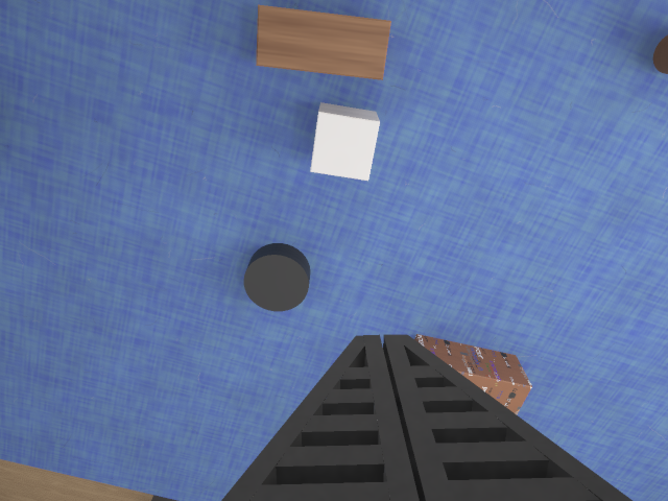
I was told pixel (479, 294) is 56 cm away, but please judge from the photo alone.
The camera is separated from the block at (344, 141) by 35 cm.
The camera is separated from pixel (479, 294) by 46 cm.
